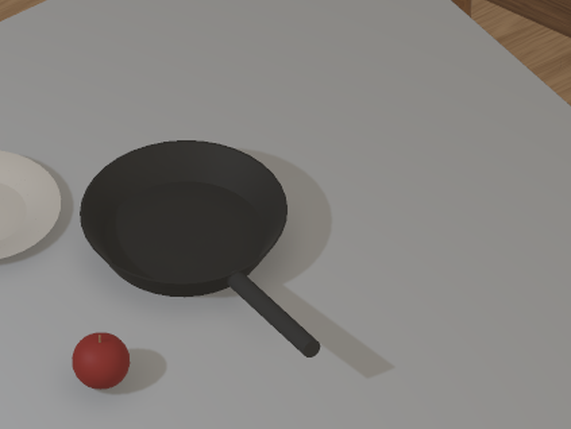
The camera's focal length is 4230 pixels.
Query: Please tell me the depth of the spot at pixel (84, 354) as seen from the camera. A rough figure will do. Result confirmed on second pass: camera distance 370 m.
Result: Roughly 4.7 m. The 370 m figure must have the wrong number or unit.
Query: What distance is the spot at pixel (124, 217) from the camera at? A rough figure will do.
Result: About 4.9 m.
